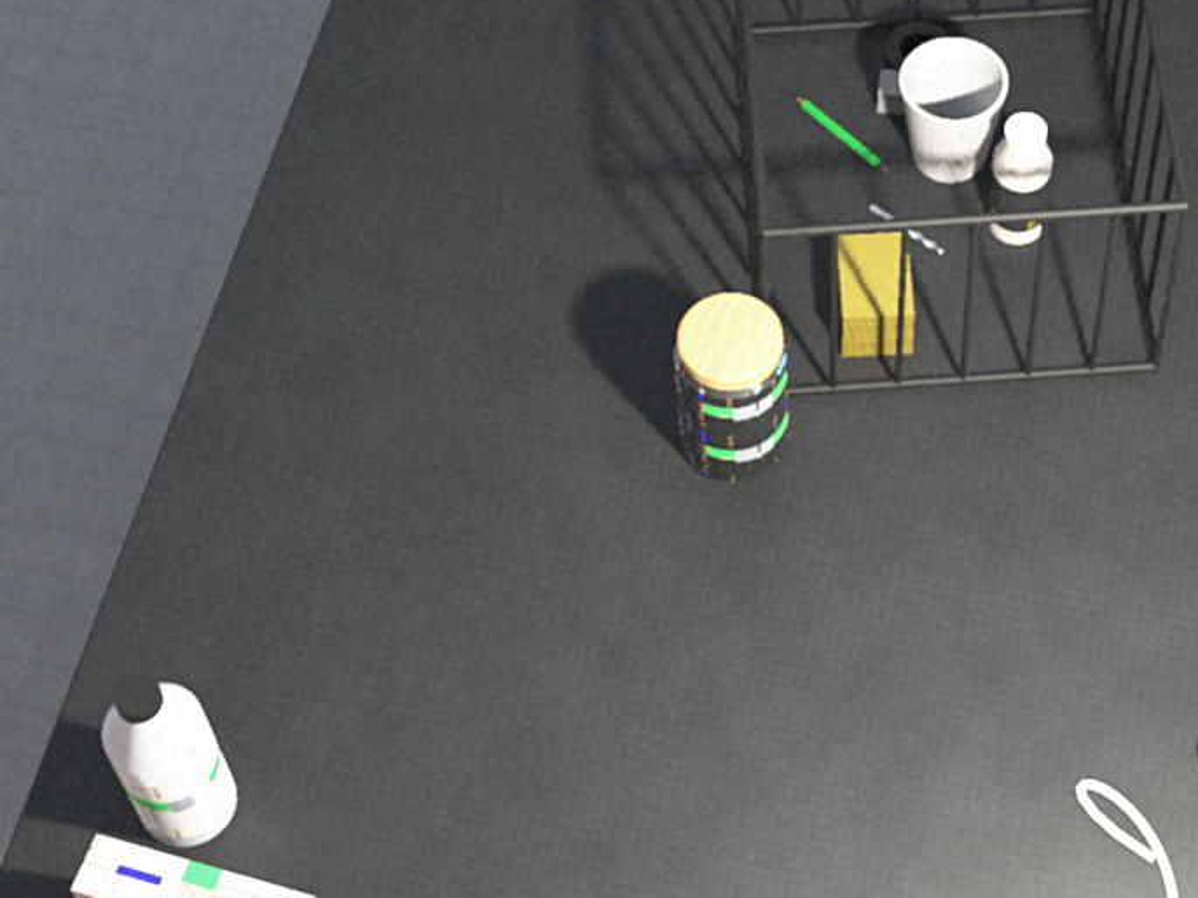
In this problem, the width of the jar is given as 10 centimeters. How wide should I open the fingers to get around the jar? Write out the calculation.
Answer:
Real size = 10.0 cm (given)
So the width is 10.0 cm.
